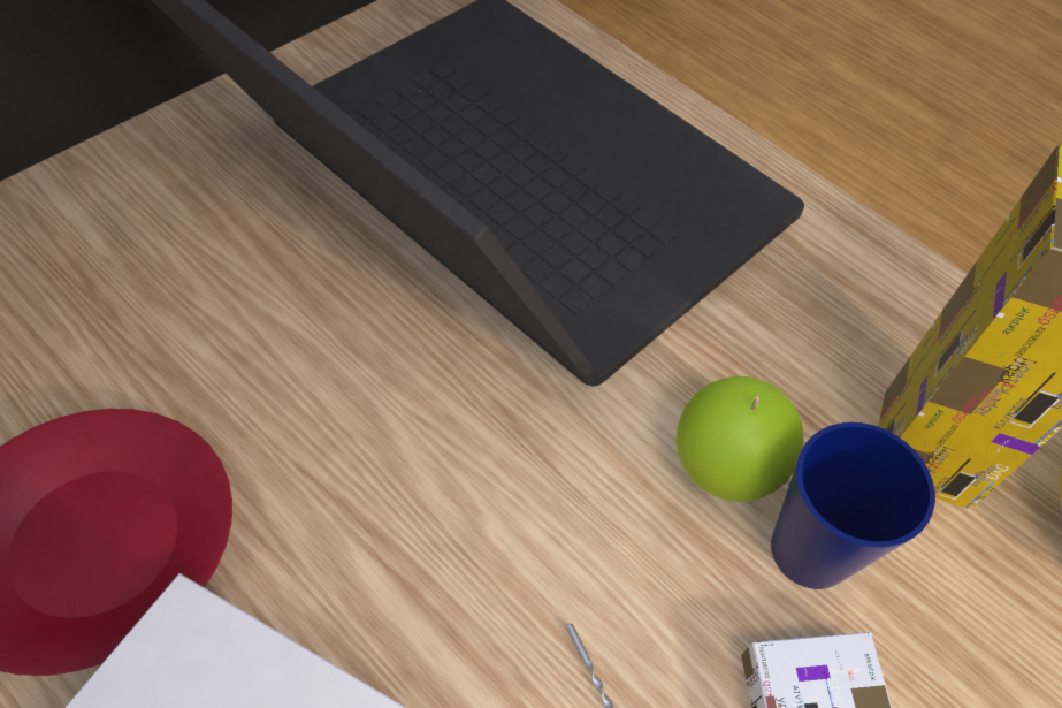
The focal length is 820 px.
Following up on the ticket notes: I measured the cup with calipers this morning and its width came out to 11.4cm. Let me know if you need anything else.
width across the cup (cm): 11.4
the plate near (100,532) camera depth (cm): 55.7
